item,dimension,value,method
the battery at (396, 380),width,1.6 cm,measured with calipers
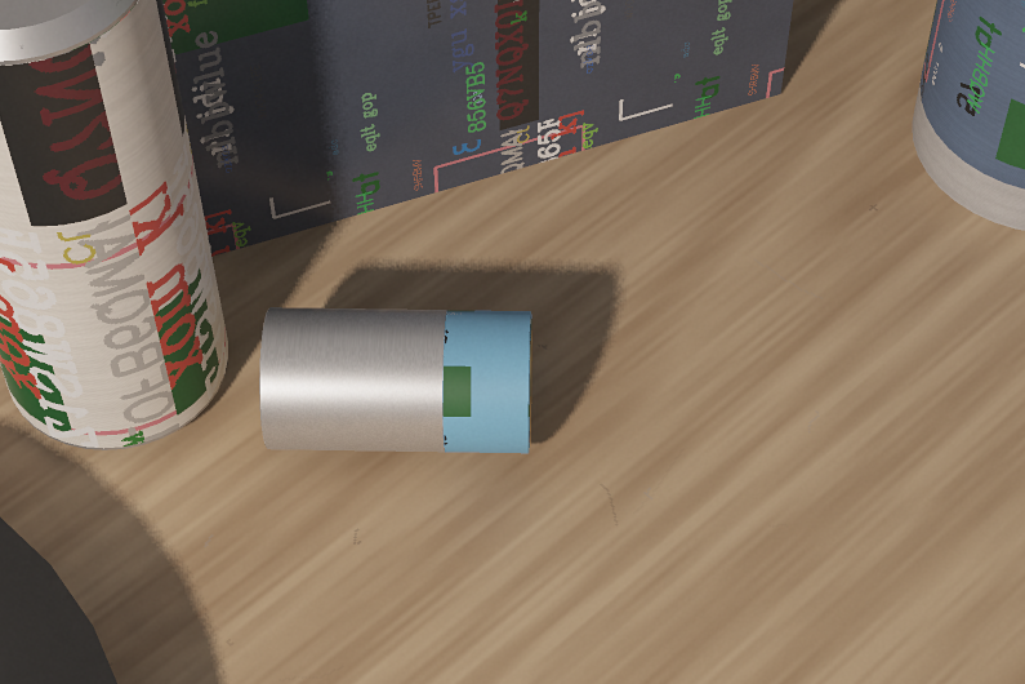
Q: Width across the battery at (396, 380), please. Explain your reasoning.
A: Actual span = 1.6 cm (from the question)
Answer: 1.6 cm
